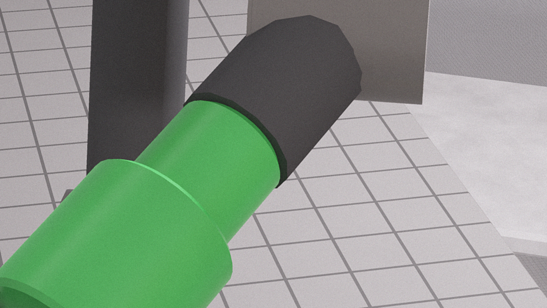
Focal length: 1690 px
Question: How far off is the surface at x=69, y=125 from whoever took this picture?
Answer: Approximately 130.5 cm

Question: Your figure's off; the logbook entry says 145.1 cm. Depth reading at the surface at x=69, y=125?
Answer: 145.1 cm

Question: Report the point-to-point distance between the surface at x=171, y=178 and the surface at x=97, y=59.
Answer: Approximately 27.4 cm

